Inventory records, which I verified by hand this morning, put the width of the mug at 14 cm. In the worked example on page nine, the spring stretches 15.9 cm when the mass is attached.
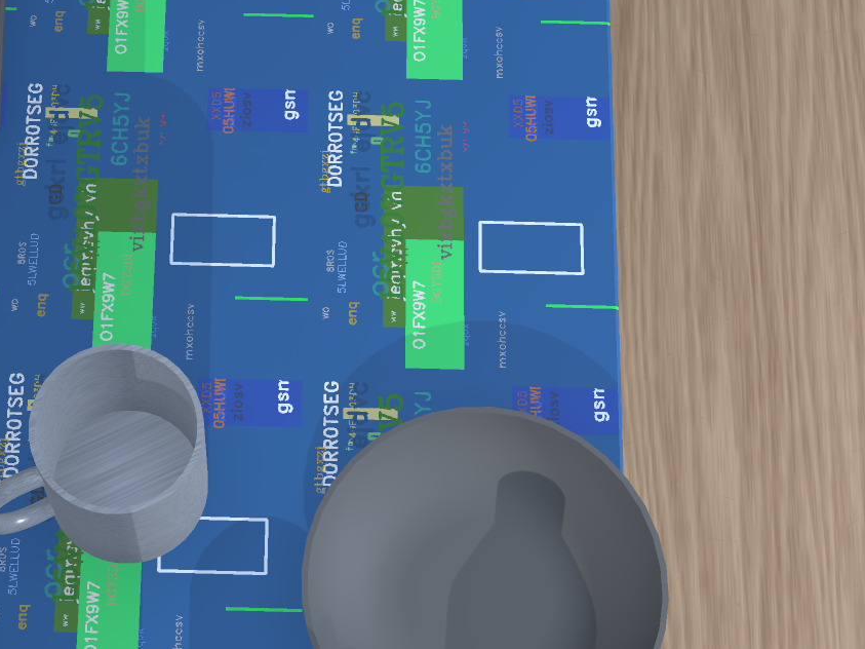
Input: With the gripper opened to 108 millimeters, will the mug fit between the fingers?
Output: No.
